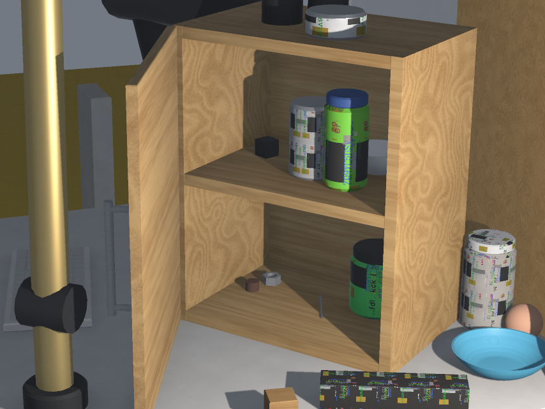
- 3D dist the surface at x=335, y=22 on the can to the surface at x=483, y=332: 1.7 feet
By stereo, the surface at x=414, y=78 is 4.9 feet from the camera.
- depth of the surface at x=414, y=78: 4.9 feet
